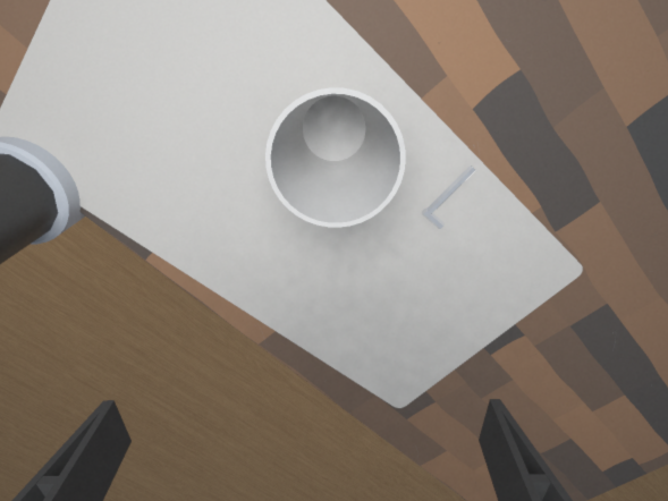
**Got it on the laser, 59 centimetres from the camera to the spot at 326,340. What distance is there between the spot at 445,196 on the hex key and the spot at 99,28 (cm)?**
About 40.7 cm

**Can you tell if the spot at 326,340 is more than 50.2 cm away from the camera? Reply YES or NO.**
YES

